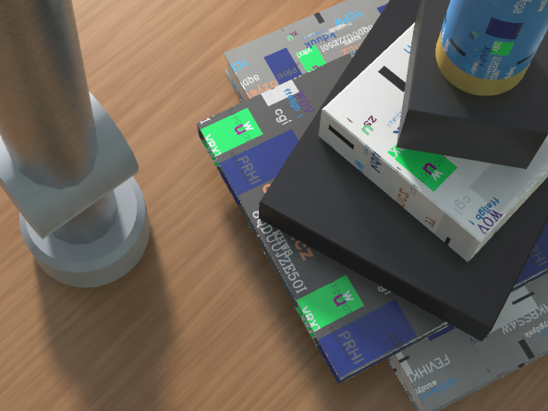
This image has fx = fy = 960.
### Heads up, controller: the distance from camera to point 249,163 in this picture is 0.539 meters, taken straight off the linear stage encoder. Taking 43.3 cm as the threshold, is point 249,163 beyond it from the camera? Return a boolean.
true

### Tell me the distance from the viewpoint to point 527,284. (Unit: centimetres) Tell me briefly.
53 cm from the camera.

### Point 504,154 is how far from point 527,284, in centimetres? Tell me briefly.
It comes to 9.5 cm.

